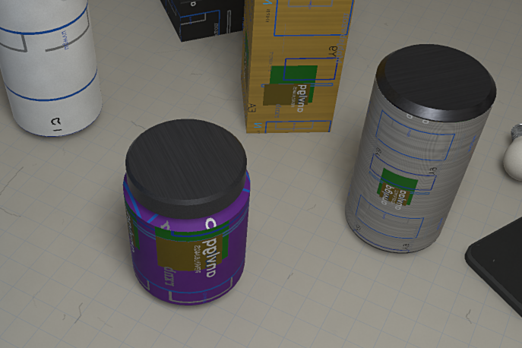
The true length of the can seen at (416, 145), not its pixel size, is 13 centimetres.
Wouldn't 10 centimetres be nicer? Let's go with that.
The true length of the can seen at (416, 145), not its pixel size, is 13 centimetres.
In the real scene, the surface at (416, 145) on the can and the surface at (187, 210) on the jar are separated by 13 centimetres, point to point.
